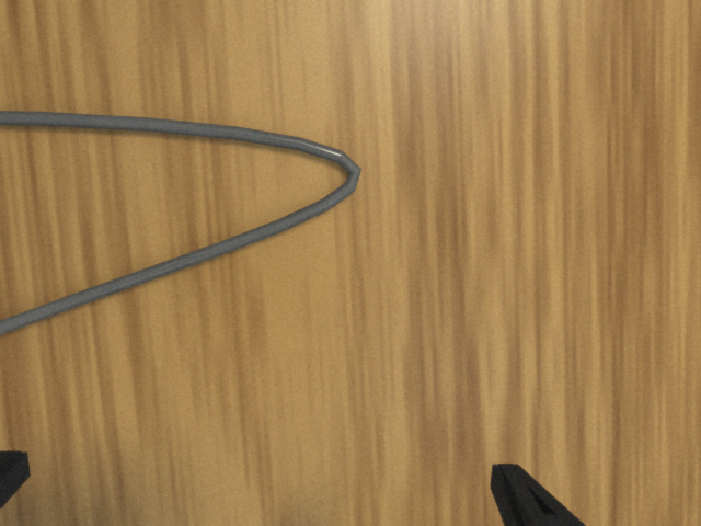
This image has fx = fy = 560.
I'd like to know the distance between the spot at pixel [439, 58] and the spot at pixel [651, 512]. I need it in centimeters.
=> Straight line: 18 centimetres.
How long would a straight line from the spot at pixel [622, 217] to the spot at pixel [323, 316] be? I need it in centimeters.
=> Approximately 11 centimetres.
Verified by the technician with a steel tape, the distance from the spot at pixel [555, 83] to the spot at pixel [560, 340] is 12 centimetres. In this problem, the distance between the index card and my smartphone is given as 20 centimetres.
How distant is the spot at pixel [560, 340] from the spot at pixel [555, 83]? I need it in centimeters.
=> The answer is 12 centimetres.
